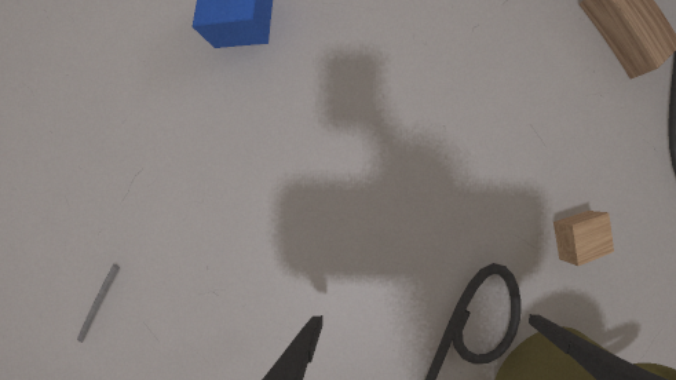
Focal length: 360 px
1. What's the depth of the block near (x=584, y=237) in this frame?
158 millimeters.
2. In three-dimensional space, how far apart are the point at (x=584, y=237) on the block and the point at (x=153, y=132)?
249 millimeters.
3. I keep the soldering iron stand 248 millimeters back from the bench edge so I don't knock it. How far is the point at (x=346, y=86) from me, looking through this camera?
188 millimeters.
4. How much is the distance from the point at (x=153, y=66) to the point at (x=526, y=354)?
278 millimeters.
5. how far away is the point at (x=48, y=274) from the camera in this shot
203 millimeters.
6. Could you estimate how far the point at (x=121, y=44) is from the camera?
198 millimeters.
